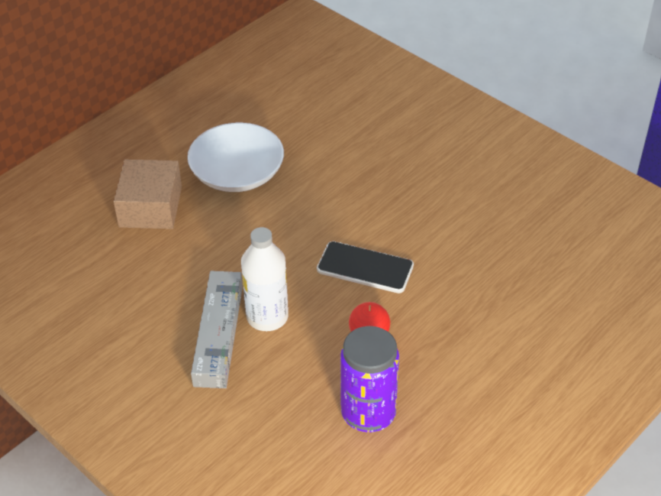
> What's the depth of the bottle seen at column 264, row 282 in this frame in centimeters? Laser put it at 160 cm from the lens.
160 cm
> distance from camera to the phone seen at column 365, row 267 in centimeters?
175 cm
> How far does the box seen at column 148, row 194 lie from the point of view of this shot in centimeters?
179 cm
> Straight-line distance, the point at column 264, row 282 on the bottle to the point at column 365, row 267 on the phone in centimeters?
21 cm
